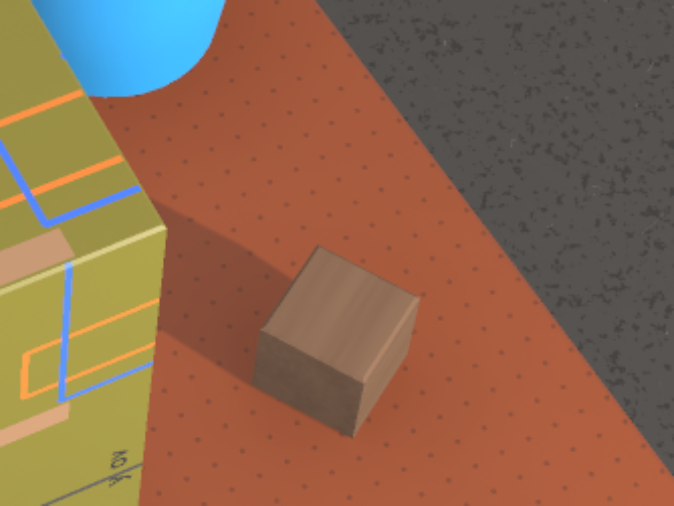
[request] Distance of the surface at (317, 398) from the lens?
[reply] About 34.2 inches.
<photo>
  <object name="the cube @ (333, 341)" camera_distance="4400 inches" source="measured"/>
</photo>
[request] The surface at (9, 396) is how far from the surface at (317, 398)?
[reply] About 6.7 inches.
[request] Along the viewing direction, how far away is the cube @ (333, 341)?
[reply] Roughly 33.7 inches. The 4400 inches figure must have the wrong number or unit.
